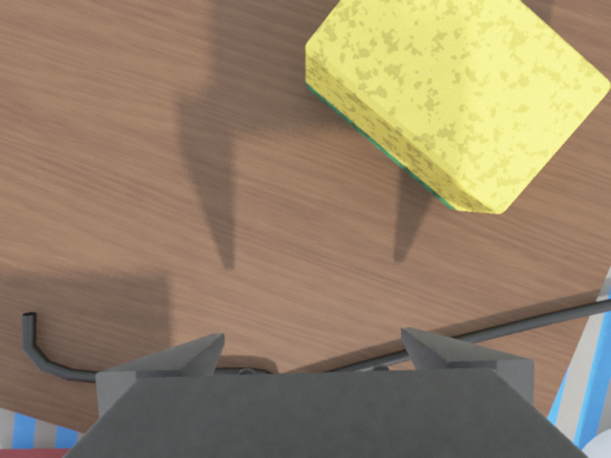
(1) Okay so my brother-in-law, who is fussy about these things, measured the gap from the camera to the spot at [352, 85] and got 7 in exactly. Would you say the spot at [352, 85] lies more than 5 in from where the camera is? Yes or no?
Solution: Yes.
